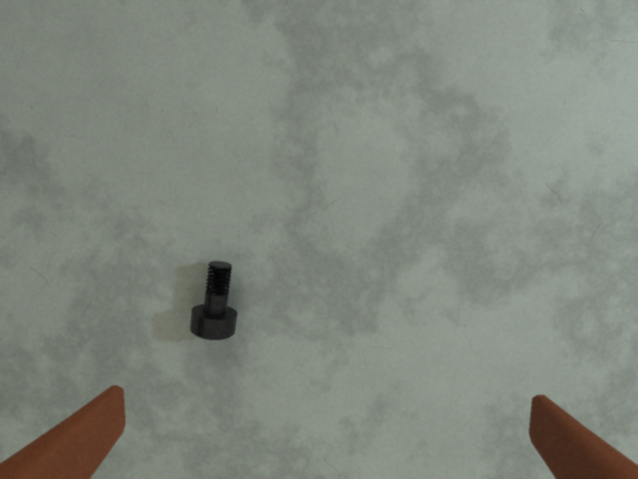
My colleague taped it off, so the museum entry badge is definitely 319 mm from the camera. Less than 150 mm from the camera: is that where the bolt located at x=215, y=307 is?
No
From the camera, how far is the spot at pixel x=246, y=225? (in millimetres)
248 mm
